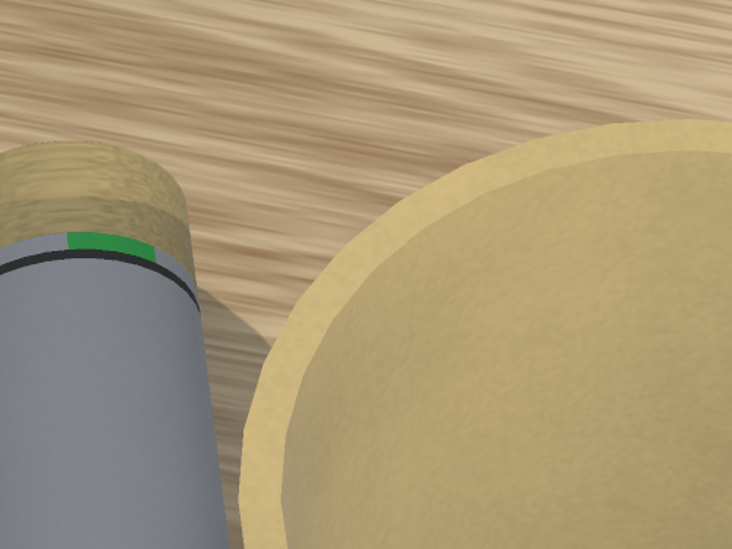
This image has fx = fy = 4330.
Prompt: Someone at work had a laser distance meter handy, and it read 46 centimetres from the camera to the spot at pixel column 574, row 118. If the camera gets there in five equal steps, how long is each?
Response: 9.2 centimetres.

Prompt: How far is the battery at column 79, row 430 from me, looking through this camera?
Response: About 40 centimetres.

